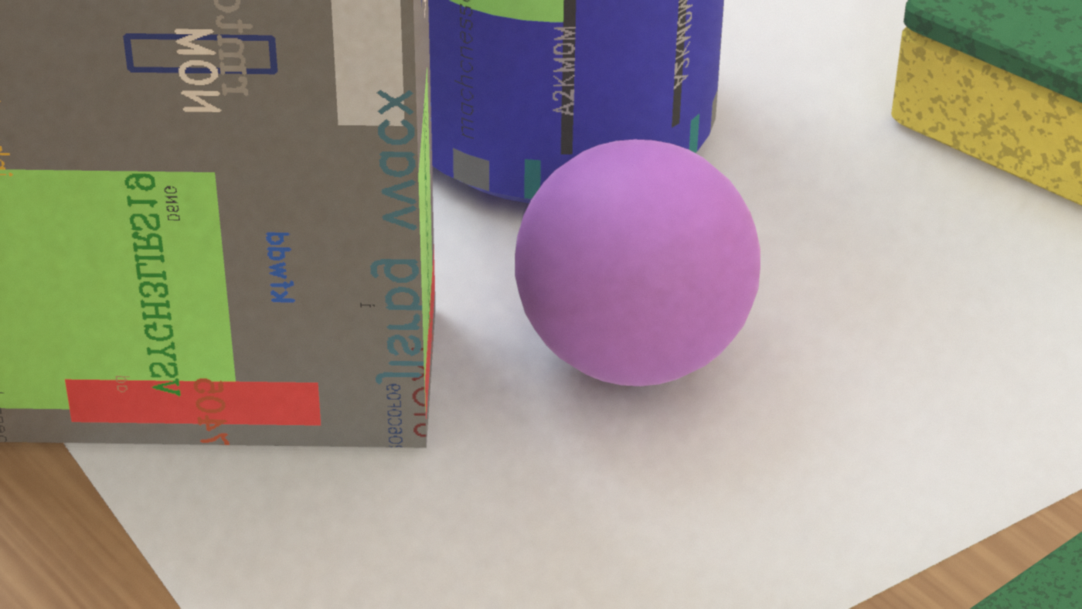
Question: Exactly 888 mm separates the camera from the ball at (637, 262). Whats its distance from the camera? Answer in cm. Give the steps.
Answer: Depth = 88.8 cm, as given
No estimate is needed, so the answer is 88.8 cm.
